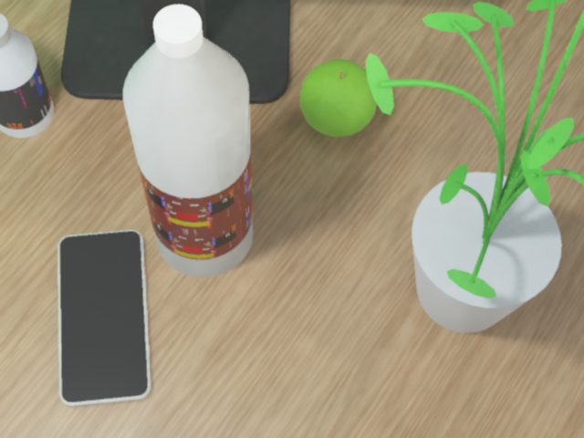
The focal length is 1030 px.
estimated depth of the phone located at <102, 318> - 88.1 cm
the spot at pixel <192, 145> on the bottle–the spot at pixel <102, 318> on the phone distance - 24.6 cm
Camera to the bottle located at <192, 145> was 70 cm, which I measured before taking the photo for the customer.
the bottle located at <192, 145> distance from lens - 70 cm
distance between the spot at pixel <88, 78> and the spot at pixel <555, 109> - 45 cm
